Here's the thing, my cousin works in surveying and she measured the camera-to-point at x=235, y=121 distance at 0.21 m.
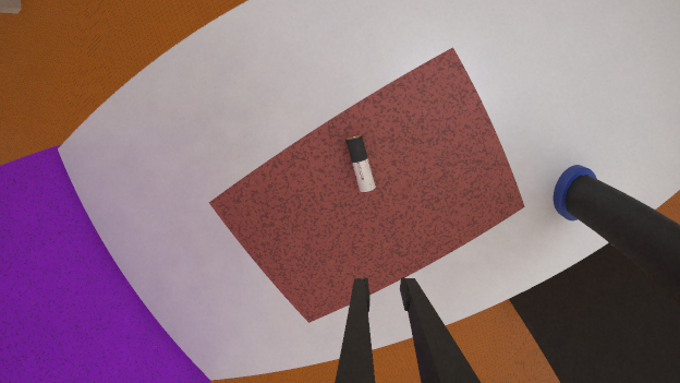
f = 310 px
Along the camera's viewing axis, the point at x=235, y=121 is 0.21 m out.
